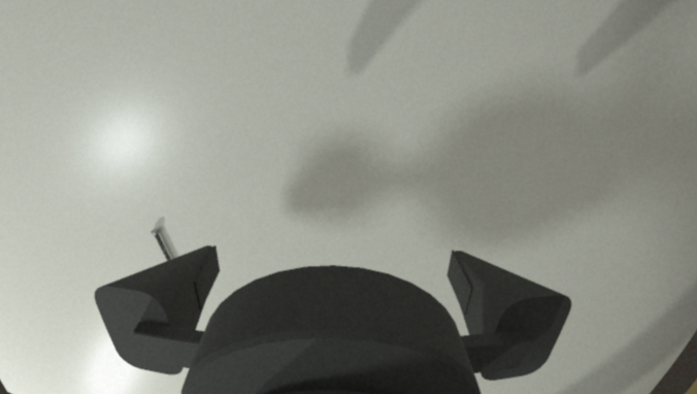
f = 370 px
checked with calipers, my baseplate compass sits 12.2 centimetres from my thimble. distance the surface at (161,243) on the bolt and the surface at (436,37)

18.8 centimetres

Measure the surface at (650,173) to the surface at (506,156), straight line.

13.2 centimetres

